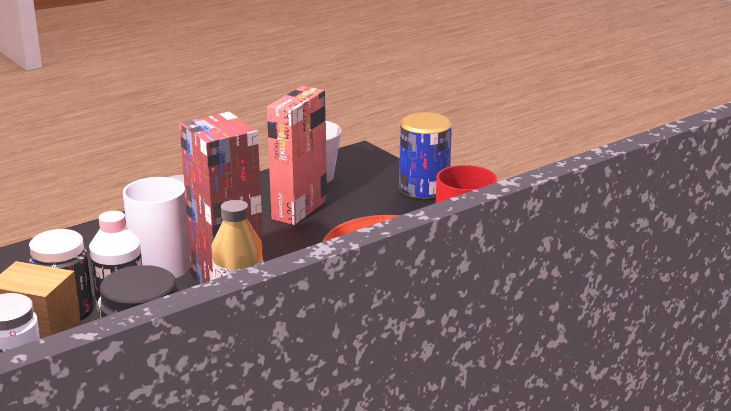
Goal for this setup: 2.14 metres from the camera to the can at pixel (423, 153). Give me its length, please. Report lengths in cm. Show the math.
Distance ≈ 167.2 cm
Opposite edges: (424, 199), (426, 112)
Apparent size = √((426 - 424)² + (199 - 112)²) = 87 px
Focal length ≈ 1160 px
Physical size = distance · apparent size / focal length = 167.2 · 87 / 1160 = 12.5 cm
